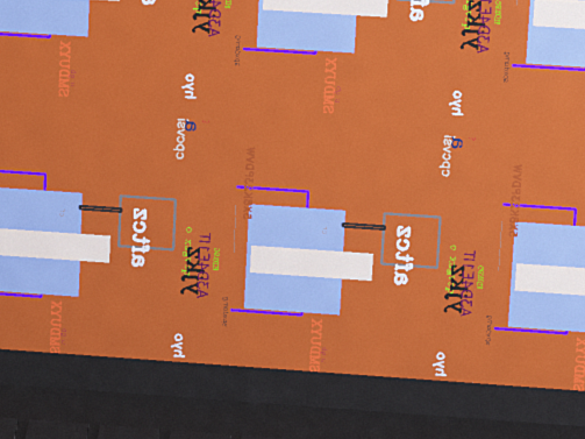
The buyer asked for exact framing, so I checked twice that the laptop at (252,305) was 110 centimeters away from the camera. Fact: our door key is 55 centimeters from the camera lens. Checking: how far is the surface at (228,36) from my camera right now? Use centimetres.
108.2 centimeters
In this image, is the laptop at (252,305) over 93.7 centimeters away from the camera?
Yes
